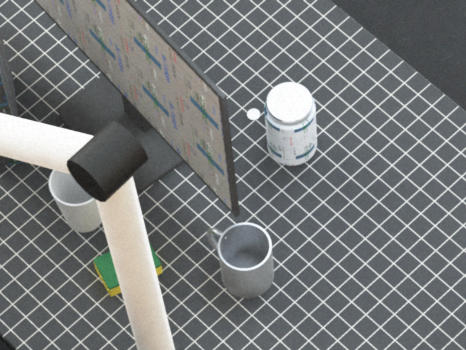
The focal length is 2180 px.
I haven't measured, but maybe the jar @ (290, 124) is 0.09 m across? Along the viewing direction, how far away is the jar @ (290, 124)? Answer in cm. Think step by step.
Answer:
True size ≈ 8.1 cm
Endpoints: (265, 125), (316, 122)
Size in pixels = √((316 - 265)² + (125 - 122)²) = 51 px
Depth = focal length × true size / size in pixels = 2180 × 8.1 / 51 = 346.2 cm
